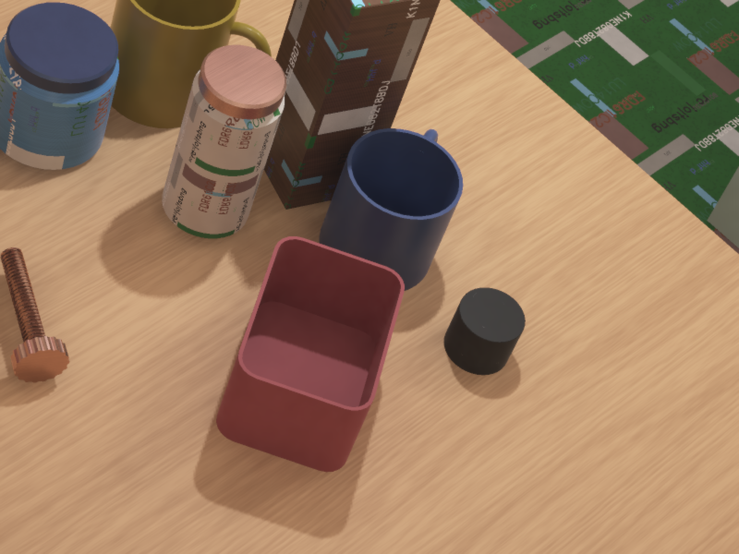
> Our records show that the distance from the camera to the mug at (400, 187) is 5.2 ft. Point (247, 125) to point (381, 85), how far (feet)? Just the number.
0.4
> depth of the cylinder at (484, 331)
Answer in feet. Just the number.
4.9
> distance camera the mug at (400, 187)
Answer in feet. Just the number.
5.2
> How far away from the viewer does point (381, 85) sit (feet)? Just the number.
4.9
